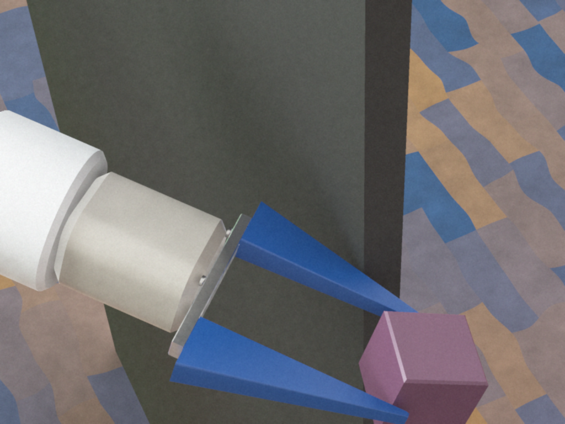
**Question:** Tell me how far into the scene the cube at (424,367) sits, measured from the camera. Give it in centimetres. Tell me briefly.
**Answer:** The camera sees the cube at (424,367) at a depth of 55.5 cm.

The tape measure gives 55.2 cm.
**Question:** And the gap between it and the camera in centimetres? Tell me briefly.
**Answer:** Along the camera's viewing axis, the cube at (424,367) is 55.2 cm out.

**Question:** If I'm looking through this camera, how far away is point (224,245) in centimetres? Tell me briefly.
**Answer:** Point (224,245) is at a depth of 59.4 cm.

